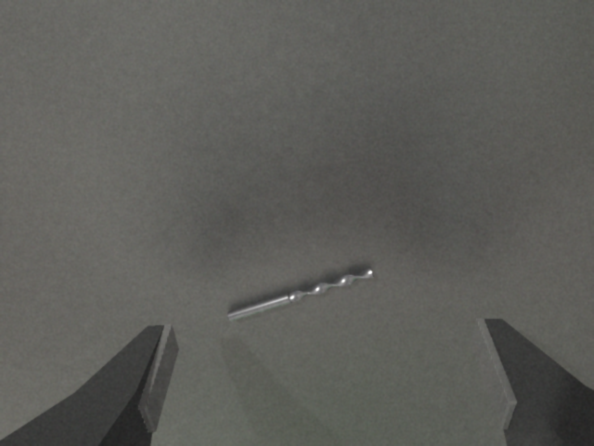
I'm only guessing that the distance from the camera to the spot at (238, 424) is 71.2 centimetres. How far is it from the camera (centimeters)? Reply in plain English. It's about 19.3 cm away.
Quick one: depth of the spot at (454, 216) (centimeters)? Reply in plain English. 13.7 cm or so.
